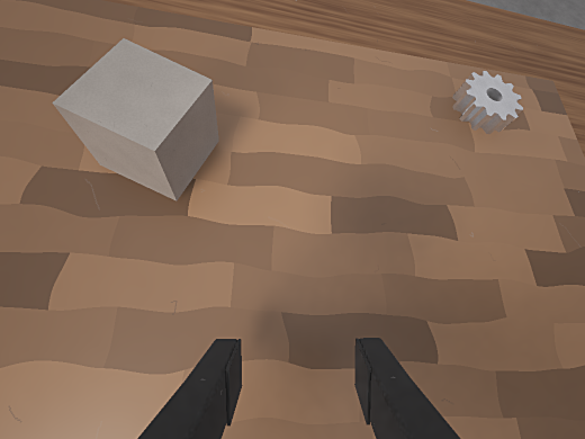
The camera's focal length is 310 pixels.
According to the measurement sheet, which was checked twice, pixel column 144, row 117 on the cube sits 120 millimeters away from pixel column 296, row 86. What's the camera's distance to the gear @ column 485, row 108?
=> 219 millimeters.
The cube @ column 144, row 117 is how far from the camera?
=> 136 millimeters.
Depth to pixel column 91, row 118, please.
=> 132 millimeters.
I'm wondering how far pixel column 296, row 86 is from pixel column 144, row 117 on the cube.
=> 120 millimeters.
